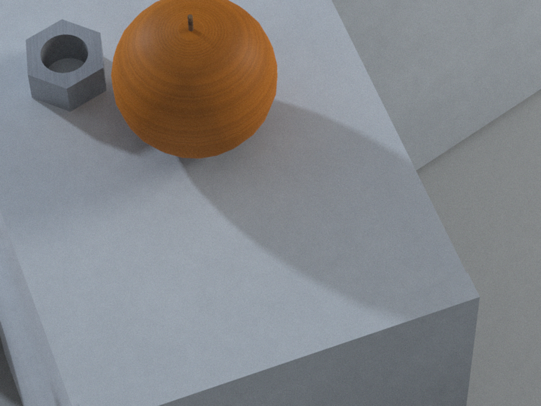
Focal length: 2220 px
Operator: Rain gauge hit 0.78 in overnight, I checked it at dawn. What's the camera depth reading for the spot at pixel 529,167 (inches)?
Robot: Seen from the camera, the spot at pixel 529,167 lies at a depth of 64 in.
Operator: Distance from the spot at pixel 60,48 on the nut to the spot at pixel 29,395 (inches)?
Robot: The Euclidean distance from the spot at pixel 60,48 on the nut to the spot at pixel 29,395 measures 12.8 in.
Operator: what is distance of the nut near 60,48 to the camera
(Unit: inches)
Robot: The depth of the nut near 60,48 is 45.3 in.
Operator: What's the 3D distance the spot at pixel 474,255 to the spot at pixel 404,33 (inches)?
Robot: A string stretched from the spot at pixel 474,255 to the spot at pixel 404,33 would measure 7.9 in.
